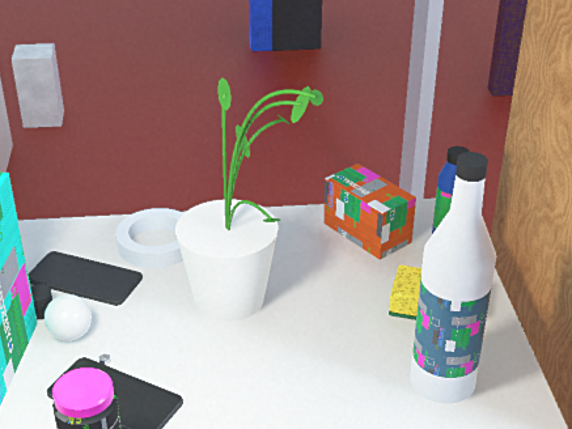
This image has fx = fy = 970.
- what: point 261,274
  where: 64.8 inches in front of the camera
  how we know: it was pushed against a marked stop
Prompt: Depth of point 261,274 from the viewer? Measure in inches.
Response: 64.8 inches

